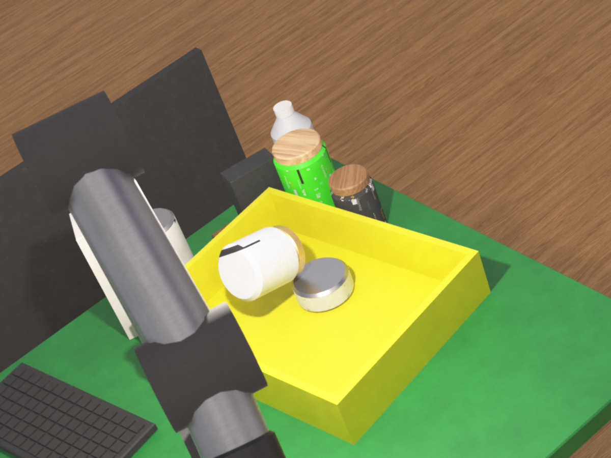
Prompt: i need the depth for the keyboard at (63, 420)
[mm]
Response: 1818 millimetres

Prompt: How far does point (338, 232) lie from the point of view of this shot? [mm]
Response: 1925 millimetres

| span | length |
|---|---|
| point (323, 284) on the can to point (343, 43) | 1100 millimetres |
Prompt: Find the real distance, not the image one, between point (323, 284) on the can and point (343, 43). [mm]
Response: 1100 millimetres

